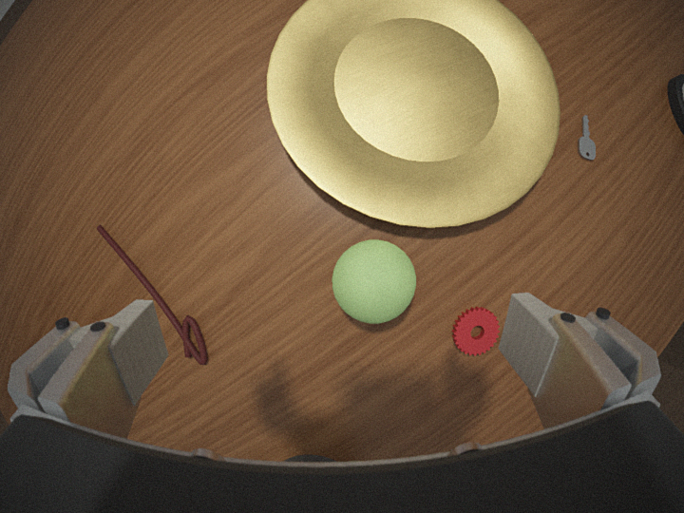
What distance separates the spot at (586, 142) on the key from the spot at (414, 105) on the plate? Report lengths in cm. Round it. approximately 17 cm
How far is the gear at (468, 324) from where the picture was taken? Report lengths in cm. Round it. approximately 23 cm
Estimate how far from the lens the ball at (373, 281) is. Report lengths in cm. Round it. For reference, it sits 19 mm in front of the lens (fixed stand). Roughly 19 cm. The 19 mm figure must have the wrong number or unit.
